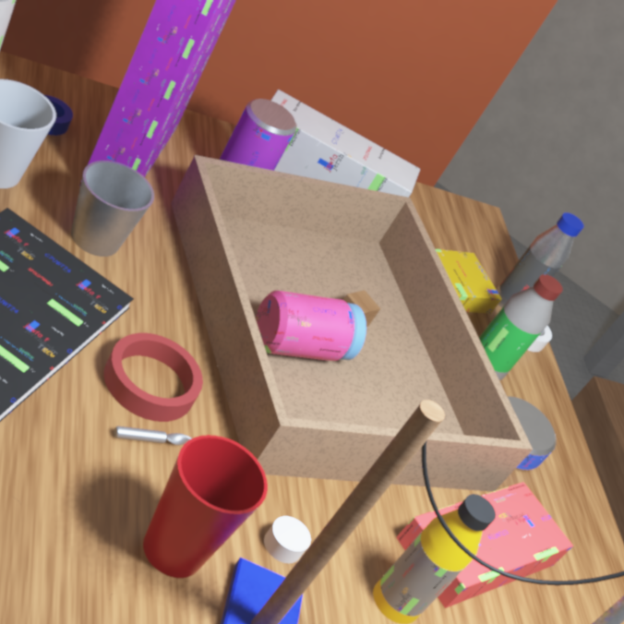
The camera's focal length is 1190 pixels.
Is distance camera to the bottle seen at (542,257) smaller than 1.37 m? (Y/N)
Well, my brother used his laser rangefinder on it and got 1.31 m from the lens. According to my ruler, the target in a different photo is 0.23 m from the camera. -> Y
